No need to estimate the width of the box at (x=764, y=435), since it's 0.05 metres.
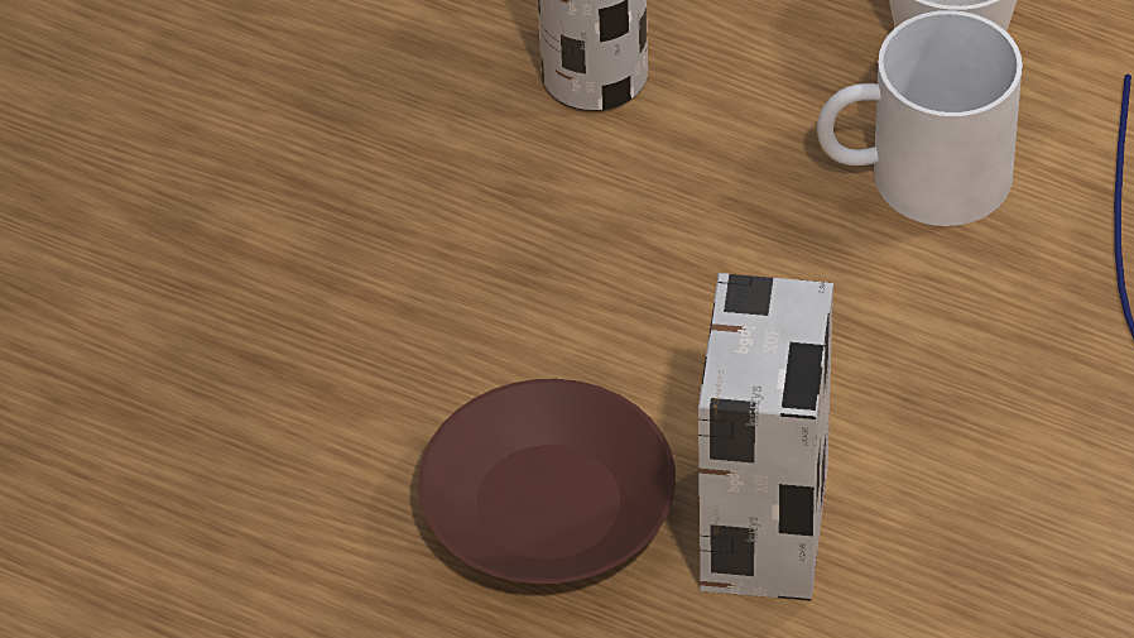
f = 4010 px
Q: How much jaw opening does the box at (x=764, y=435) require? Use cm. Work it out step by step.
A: Actual span = 5.0 cm (as stated)
There's nothing to calculate: the width is 5.0 cm.
